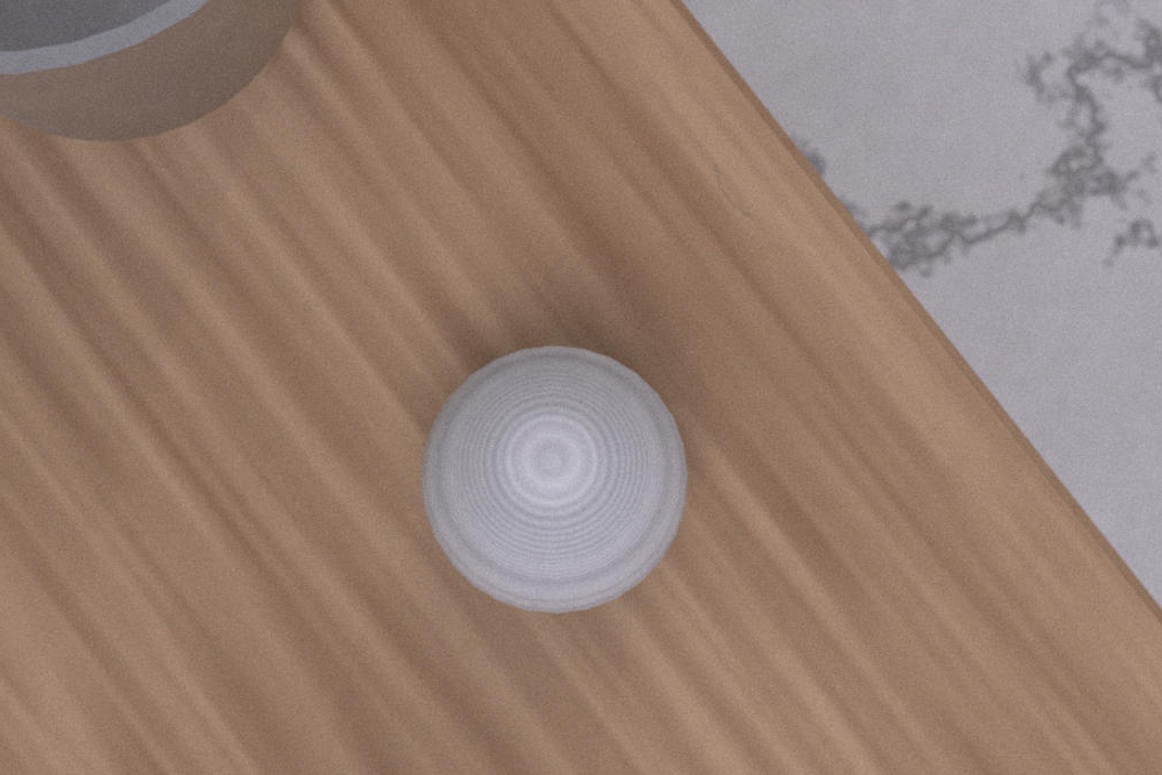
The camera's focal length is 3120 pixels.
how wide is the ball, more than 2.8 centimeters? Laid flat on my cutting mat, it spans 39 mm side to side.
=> yes
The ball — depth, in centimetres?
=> 44.9
